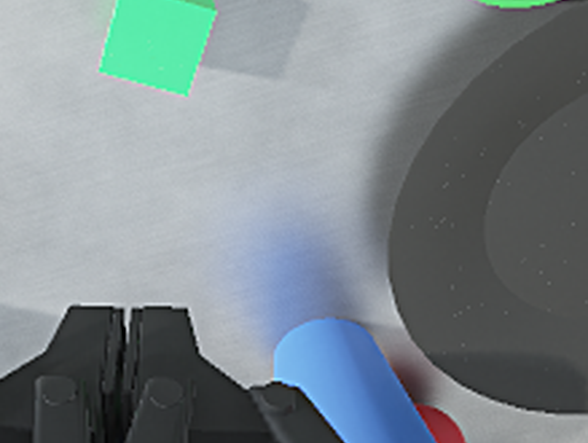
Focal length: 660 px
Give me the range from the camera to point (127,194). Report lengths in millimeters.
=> 309 mm
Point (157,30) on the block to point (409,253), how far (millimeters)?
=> 165 mm
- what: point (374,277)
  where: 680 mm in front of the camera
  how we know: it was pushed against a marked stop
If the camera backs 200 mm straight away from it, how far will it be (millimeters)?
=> 880 mm
